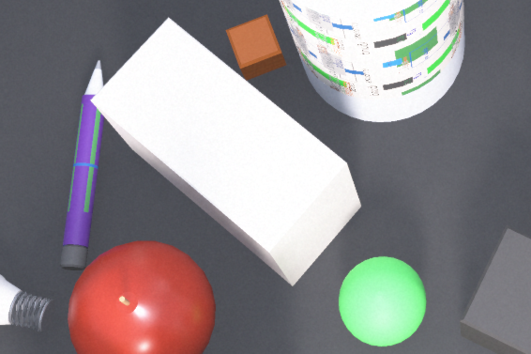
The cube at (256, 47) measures 22 mm across.
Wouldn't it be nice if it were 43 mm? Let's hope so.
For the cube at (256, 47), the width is 22 mm.
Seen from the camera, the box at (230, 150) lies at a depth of 671 mm.
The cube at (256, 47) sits 758 mm from the camera.
